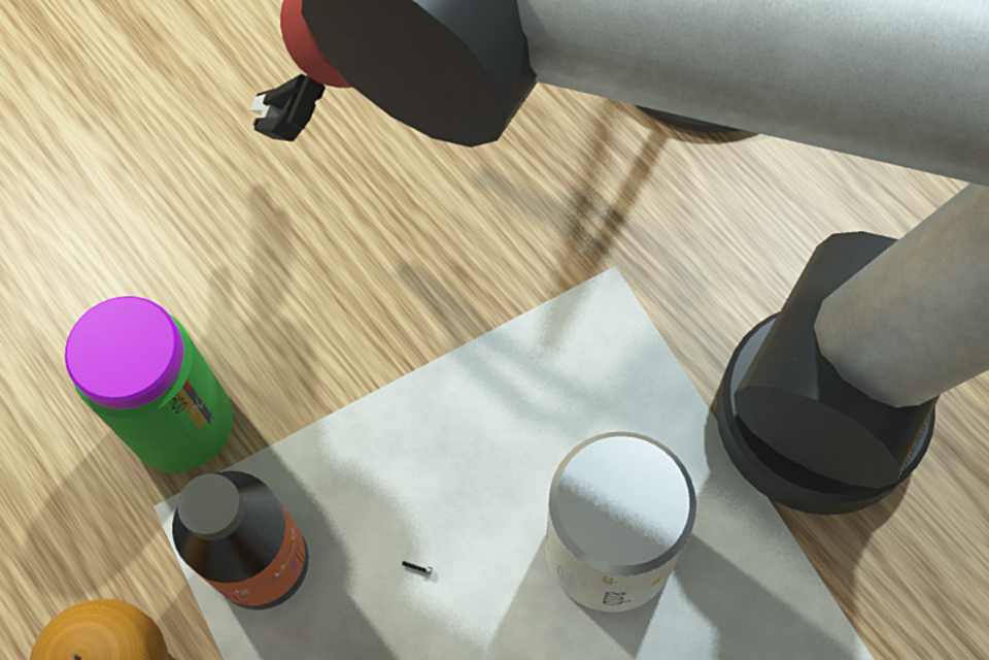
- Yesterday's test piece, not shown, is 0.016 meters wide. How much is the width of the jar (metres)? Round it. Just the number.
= 0.06
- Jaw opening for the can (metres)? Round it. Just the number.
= 0.07
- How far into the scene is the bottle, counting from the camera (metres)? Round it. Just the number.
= 0.63
